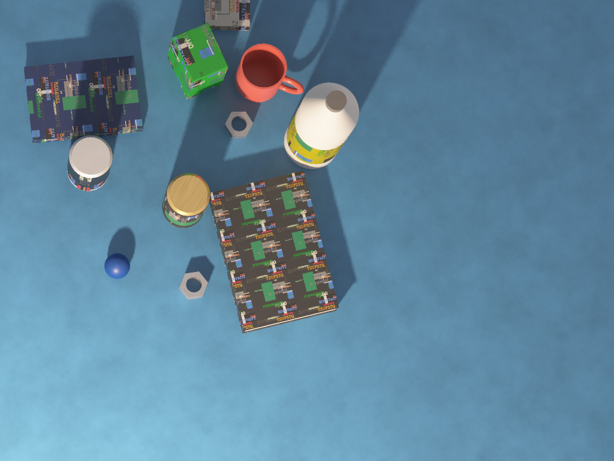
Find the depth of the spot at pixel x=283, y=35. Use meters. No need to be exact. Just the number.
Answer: 4.1
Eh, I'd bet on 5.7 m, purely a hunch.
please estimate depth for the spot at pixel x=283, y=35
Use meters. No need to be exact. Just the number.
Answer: 4.1
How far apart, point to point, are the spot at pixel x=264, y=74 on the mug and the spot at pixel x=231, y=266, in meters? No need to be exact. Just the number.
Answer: 0.3
